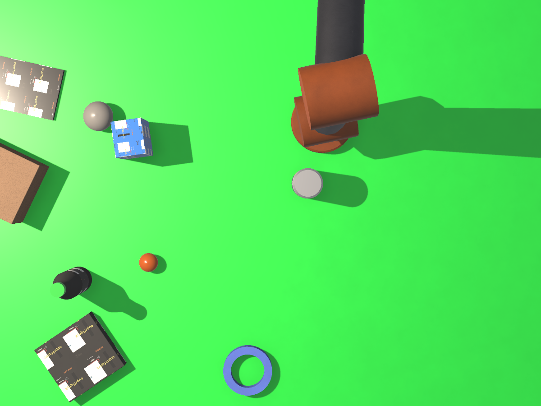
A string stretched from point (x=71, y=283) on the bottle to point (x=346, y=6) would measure 2.8 ft.
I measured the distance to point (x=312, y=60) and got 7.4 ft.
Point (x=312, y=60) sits 7.4 ft from the camera.
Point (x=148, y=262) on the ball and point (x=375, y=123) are 2 ft apart.
